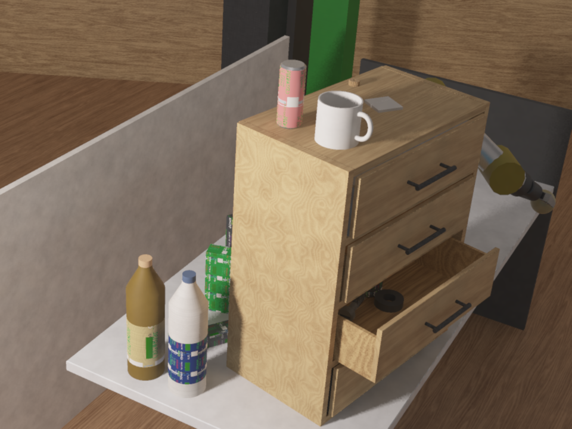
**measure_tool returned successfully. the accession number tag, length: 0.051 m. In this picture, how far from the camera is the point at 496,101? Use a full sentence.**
The distance from the camera to the point at 496,101 is 3.21 m.

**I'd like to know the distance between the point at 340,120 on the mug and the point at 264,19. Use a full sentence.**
The point at 340,120 on the mug and the point at 264,19 are 2.47 m apart.

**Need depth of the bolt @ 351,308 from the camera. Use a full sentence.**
The depth at the bolt @ 351,308 is 2.17 m.

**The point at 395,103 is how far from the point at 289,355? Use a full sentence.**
Measured in 3D, the distance from the point at 289,355 to the point at 395,103 is 0.61 m.

